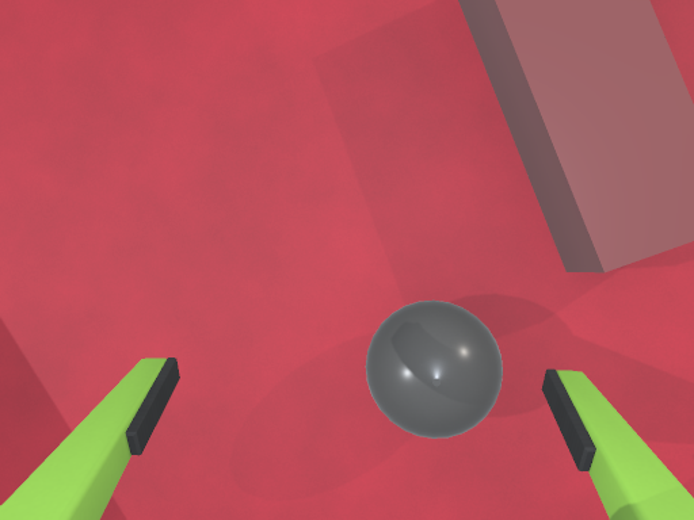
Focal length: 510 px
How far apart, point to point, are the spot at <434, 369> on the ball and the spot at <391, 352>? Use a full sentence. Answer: The segment joining the spot at <434, 369> on the ball and the spot at <391, 352> has a length of 0.015 m.
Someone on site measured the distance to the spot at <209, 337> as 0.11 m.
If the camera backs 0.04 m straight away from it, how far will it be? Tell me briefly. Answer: It works out to 0.15 m.
